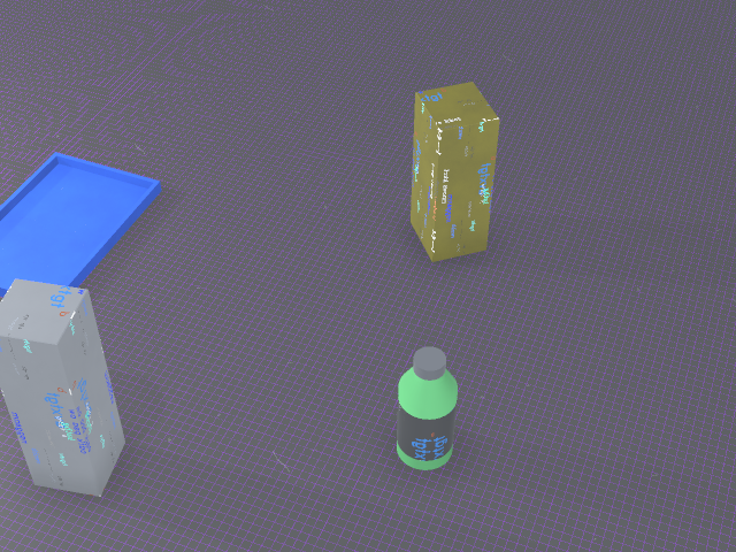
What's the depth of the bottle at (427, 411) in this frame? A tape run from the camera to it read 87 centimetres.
87 centimetres.
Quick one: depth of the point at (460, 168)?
Roughly 103.5 centimetres.
